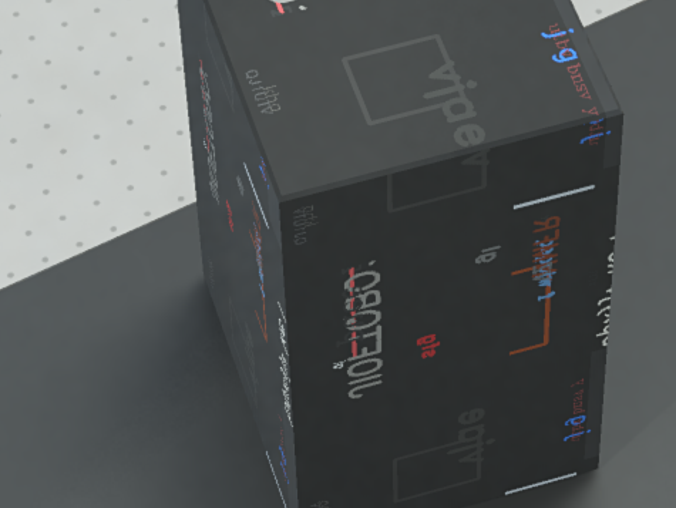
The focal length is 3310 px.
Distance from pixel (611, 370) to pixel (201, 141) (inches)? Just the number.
4.3
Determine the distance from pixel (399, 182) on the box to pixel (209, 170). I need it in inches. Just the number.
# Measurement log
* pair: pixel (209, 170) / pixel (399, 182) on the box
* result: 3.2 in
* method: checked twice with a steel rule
3.2
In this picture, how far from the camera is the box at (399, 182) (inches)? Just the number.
22.5
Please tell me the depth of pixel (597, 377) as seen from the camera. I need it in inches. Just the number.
25.3
